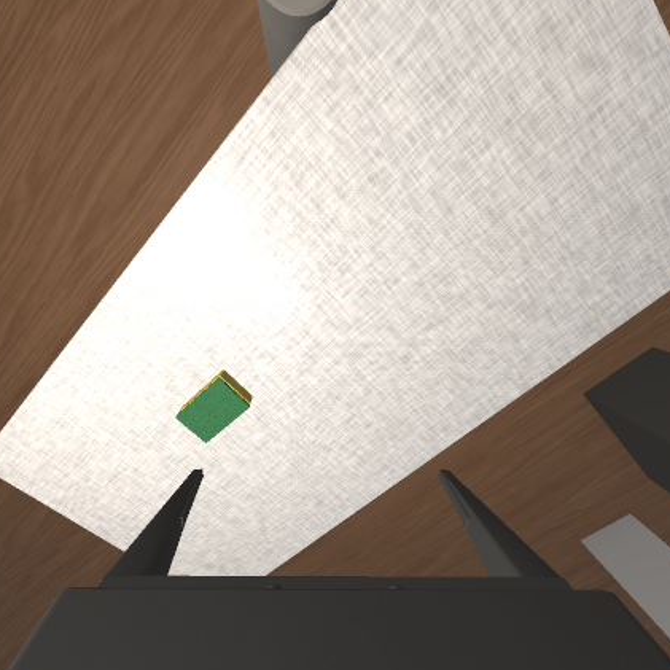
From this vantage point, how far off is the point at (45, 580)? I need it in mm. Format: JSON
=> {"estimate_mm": 1284}
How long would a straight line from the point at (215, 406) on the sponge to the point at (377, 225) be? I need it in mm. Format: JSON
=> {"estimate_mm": 313}
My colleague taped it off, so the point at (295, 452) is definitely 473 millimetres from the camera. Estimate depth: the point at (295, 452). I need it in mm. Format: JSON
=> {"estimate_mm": 473}
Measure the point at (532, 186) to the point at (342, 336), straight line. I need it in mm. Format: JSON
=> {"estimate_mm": 275}
